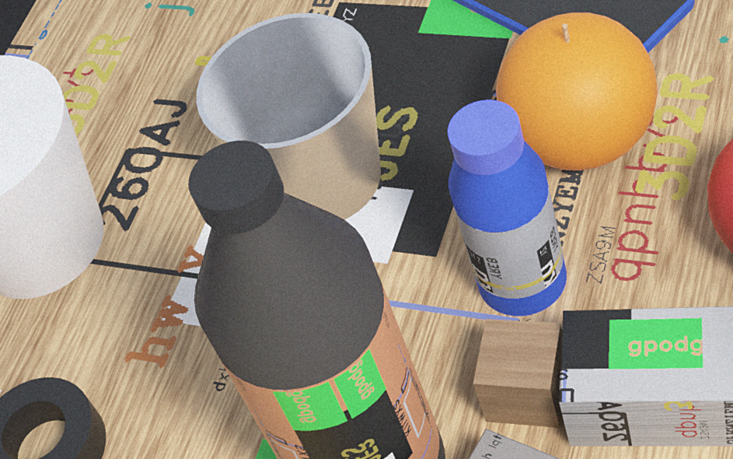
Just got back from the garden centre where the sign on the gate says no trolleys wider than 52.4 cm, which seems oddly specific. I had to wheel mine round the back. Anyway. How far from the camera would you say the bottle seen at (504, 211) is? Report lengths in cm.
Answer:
60.7
